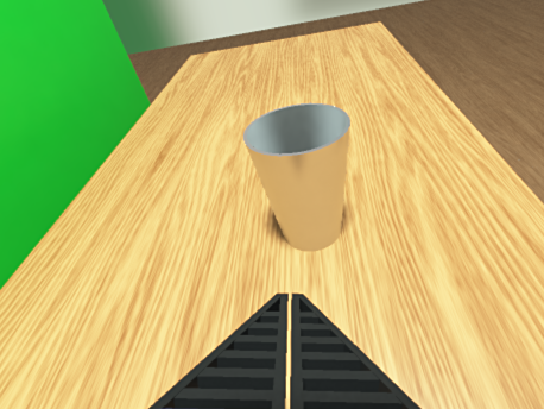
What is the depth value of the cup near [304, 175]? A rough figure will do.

~22 cm.

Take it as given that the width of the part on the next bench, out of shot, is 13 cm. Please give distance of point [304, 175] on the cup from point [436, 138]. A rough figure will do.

~26 cm.

